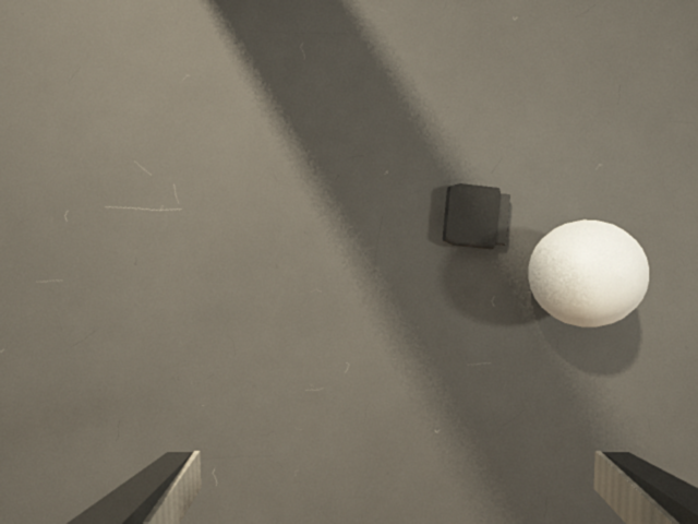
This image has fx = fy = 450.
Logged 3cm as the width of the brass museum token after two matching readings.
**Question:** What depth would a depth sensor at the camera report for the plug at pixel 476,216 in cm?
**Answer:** 25.7 centimeters

